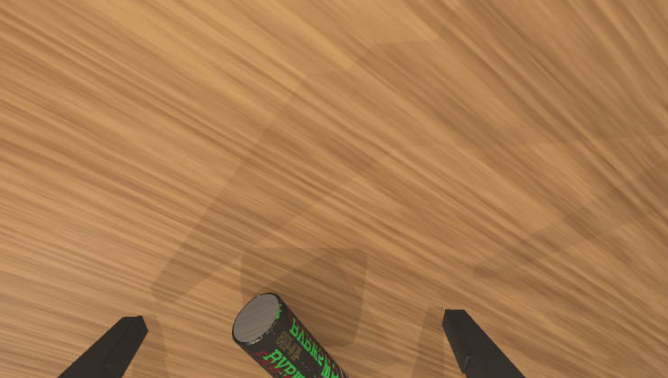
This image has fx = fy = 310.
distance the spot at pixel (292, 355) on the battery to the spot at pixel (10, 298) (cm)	9.4
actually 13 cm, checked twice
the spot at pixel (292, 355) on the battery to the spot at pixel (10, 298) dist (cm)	13
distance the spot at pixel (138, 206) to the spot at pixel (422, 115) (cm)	11.2
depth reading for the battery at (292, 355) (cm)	13.1
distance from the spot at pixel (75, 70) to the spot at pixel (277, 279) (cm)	10.6
